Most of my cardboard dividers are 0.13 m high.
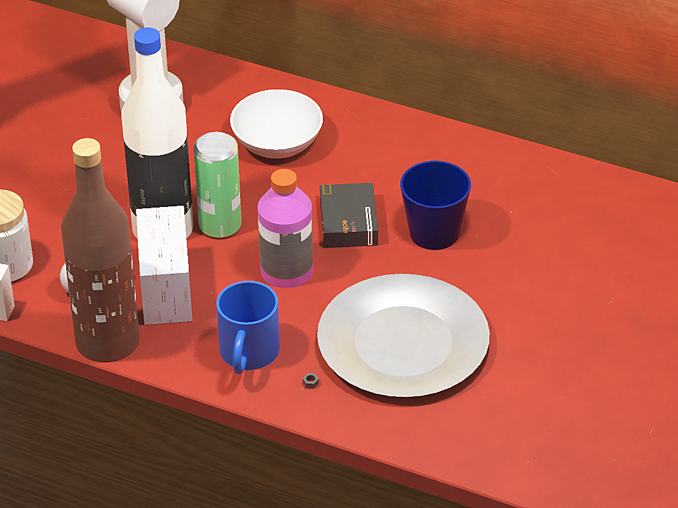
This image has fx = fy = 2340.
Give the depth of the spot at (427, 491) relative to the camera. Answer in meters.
2.63

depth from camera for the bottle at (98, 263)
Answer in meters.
2.63

